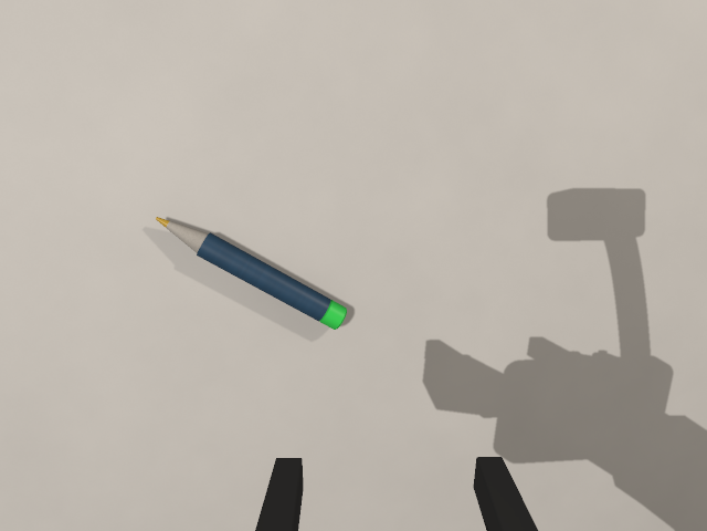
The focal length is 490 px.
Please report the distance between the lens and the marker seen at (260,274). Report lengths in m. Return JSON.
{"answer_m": 0.249}

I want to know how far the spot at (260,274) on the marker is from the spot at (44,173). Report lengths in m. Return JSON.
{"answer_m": 0.116}

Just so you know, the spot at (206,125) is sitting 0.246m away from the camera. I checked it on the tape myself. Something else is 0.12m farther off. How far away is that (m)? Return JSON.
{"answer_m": 0.366}

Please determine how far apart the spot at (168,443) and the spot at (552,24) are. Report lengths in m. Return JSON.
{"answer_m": 0.309}

